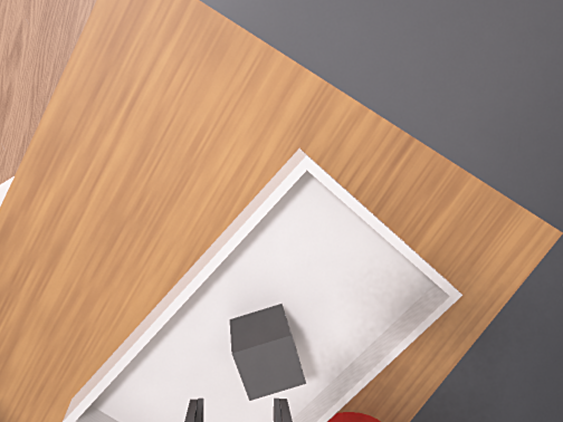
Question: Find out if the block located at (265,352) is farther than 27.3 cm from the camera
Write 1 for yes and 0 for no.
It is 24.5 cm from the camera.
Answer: 0

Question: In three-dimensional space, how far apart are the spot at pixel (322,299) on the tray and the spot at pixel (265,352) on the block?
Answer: 5.1 cm

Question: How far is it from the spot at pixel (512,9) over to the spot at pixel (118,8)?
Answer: 19.8 cm

